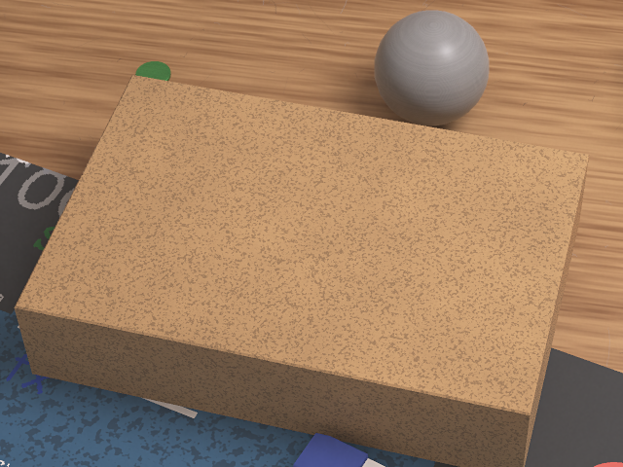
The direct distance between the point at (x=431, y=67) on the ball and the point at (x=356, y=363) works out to 17.8 centimetres.
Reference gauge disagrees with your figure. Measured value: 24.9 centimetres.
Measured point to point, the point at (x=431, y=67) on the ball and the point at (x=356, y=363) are 24.9 centimetres apart.
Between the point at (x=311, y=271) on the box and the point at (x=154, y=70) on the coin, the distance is 28.1 centimetres.
